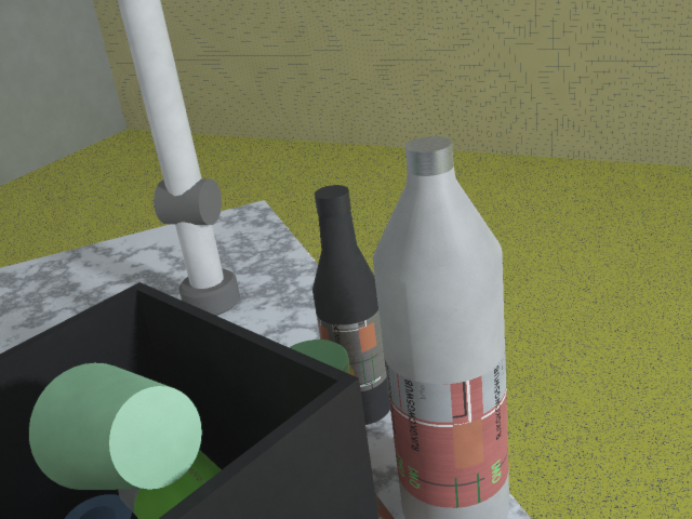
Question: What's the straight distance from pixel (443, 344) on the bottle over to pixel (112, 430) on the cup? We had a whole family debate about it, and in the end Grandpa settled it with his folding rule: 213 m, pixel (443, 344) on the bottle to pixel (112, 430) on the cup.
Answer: That 213 m doesn't fit this picture. I'd estimate 213 mm.

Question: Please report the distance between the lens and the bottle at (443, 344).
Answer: 491 mm.

